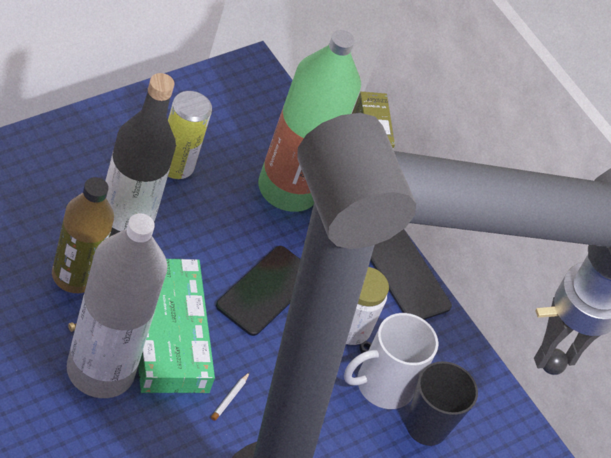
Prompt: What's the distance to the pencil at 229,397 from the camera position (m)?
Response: 2.54 meters

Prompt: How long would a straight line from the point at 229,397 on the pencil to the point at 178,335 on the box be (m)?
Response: 0.1 meters

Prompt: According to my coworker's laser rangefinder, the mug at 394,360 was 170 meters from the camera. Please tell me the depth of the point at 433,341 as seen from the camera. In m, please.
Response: 2.55 meters

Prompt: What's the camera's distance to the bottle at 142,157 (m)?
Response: 2.5 meters

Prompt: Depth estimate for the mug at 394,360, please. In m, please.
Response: That 170 meters doesn't fit this picture. I'd estimate 2.51 meters.

